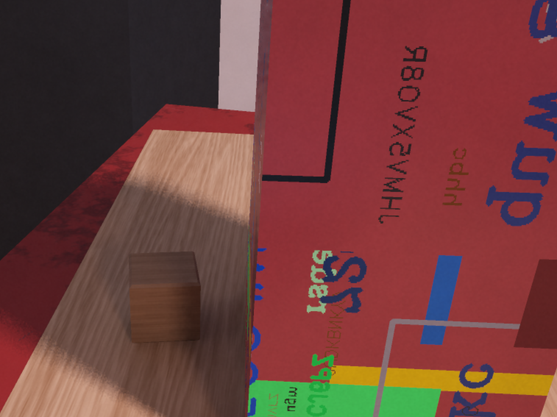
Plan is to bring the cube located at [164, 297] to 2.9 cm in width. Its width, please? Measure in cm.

about 2.1 cm

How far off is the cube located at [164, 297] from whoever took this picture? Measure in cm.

about 20.8 cm

